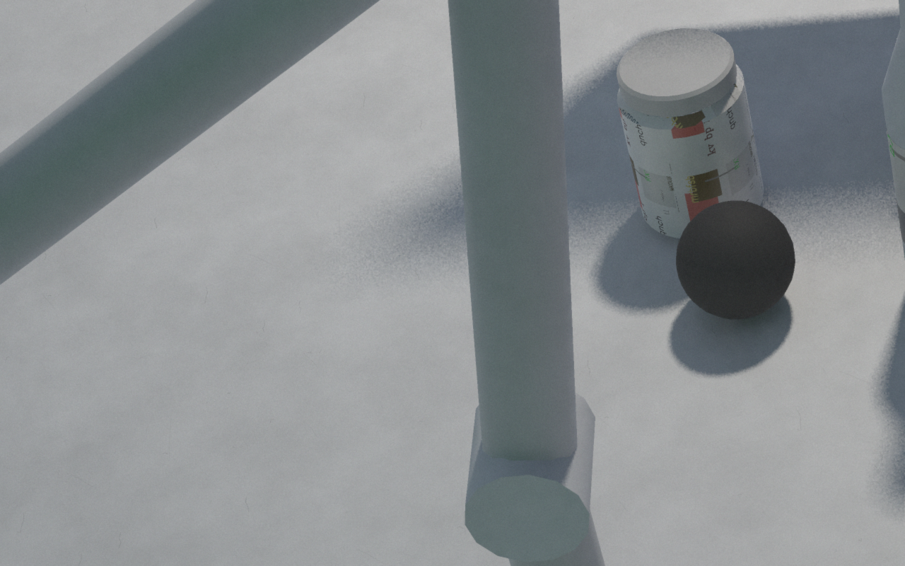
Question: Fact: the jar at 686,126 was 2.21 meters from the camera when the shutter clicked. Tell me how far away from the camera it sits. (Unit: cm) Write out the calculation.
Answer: Depth ≈ 221.0 cm (as stated)
Answer: 221.0 cm
